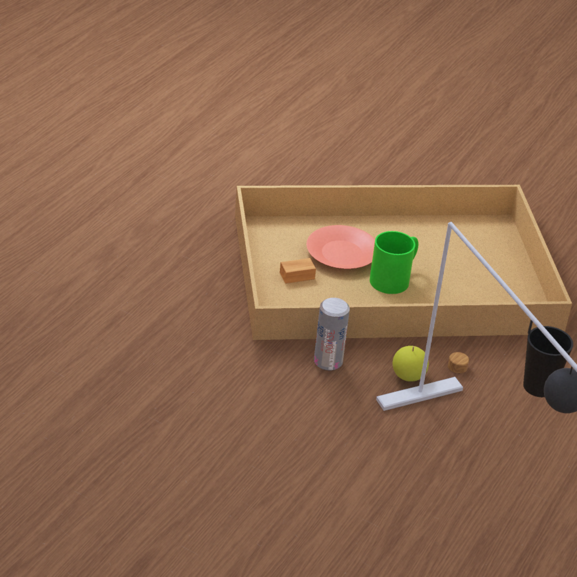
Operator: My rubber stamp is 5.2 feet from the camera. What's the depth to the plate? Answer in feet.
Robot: 9.1
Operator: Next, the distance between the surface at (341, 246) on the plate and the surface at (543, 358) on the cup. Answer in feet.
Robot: 2.7
